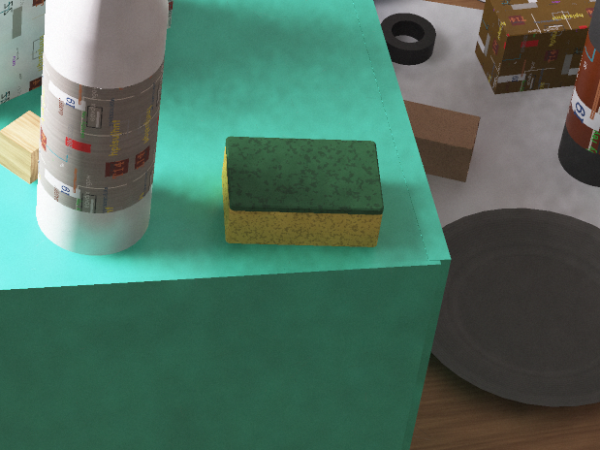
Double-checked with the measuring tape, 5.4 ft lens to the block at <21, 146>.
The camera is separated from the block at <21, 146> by 5.4 ft.
